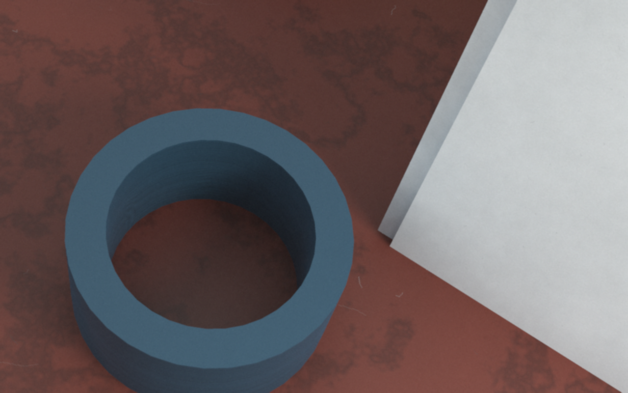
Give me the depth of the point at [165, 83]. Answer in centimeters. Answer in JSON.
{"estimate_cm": 46}
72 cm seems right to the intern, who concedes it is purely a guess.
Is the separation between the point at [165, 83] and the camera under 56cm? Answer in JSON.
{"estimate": true}
